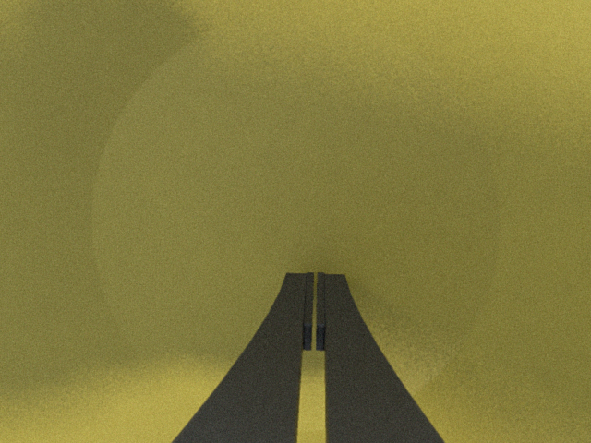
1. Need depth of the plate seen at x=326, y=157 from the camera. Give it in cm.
14.9
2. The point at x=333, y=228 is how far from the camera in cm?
15
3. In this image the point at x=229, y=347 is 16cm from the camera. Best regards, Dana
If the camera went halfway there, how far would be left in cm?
8
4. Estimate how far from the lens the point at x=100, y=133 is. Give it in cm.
16.7
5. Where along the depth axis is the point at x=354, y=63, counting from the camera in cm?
14.8
